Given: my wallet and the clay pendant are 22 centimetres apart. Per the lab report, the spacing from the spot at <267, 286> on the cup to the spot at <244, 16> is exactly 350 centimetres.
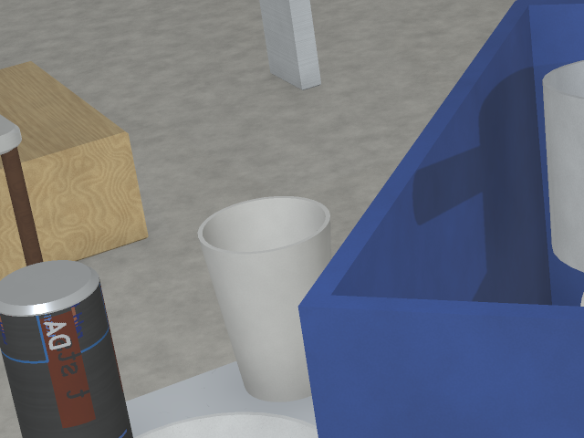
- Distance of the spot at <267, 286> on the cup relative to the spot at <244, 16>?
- 350 centimetres.
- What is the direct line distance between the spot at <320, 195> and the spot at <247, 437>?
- About 227 centimetres.
